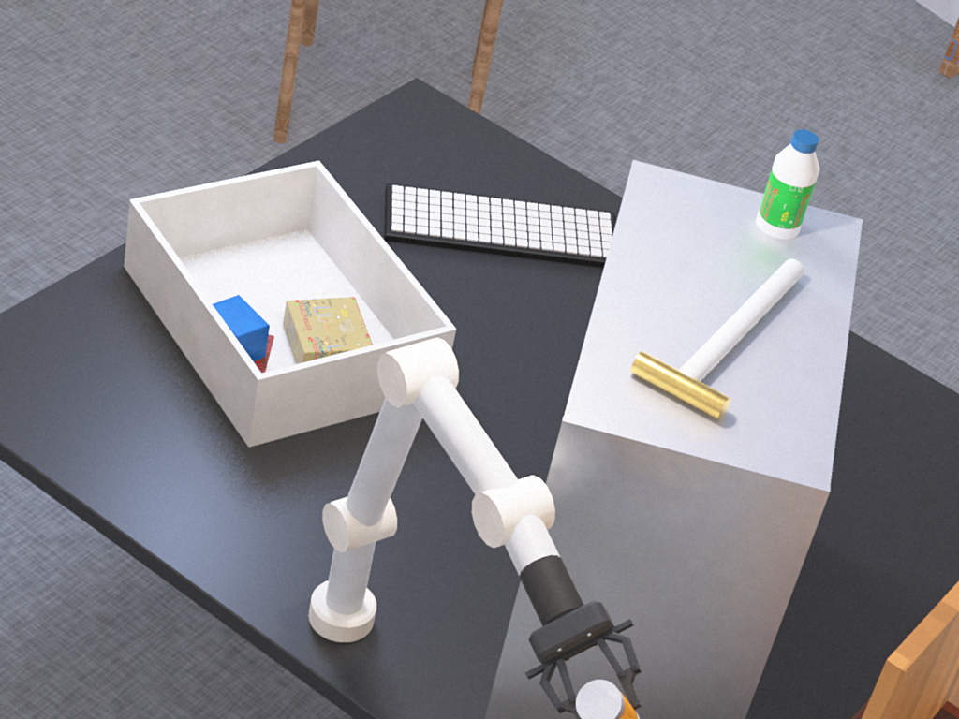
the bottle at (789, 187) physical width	0.05 m
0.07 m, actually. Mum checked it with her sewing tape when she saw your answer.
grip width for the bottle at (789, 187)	0.07 m
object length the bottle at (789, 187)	0.18 m
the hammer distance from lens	3.35 m
